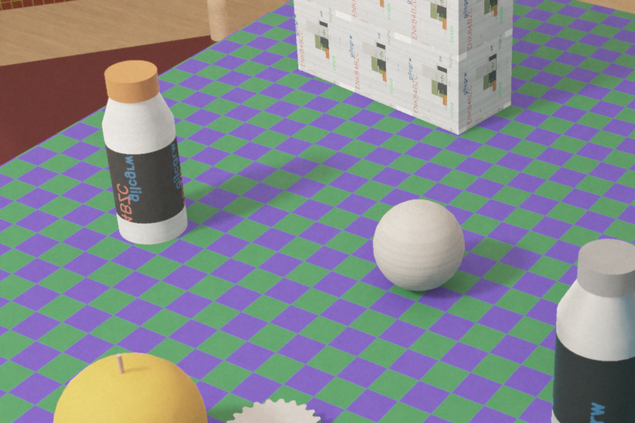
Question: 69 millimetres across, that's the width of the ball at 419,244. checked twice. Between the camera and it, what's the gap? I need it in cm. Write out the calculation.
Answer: Actual span ≈ 6.9 cm (from the question)
Edges: (373, 245), (464, 245)
Apparent span = 464 − 373 = 91 px
Focal length ≈ 1370 px
Depth = focal length × actual span ÷ apparent span = 1370 × 6.9 ÷ 91 = 103.9 cm
